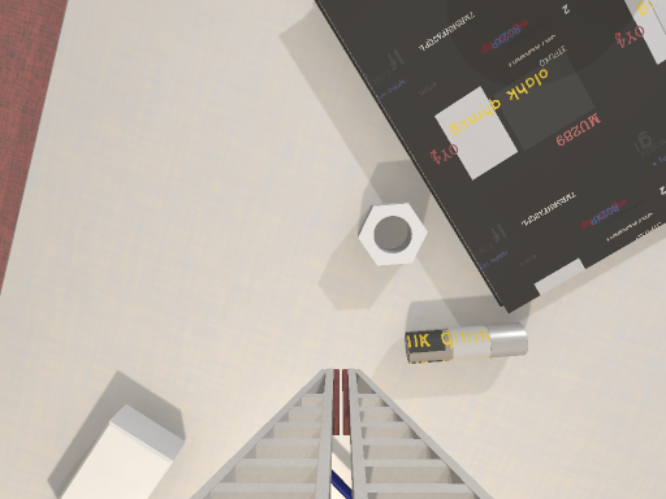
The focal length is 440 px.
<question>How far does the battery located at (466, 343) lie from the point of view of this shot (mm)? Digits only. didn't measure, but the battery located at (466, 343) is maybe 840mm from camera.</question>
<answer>240</answer>
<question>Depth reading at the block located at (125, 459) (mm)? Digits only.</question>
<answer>253</answer>
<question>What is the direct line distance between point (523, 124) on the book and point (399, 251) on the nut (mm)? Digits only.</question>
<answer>91</answer>
